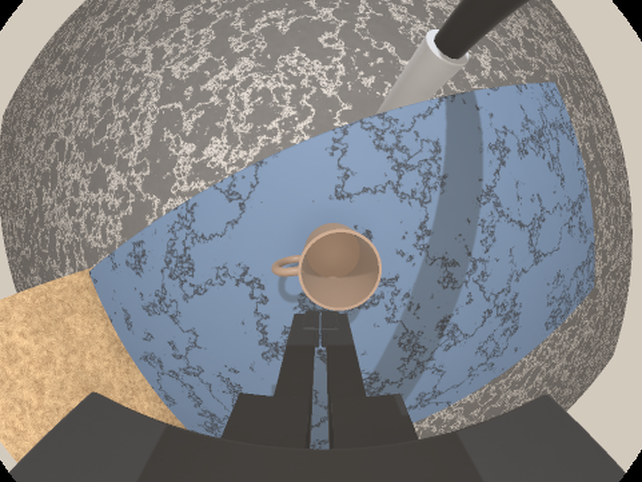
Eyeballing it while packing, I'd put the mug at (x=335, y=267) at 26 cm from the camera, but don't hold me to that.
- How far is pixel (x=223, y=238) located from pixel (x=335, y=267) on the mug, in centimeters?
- ~17.5 cm
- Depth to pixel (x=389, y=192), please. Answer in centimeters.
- ~33.7 cm
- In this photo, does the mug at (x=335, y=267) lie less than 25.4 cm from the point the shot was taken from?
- no
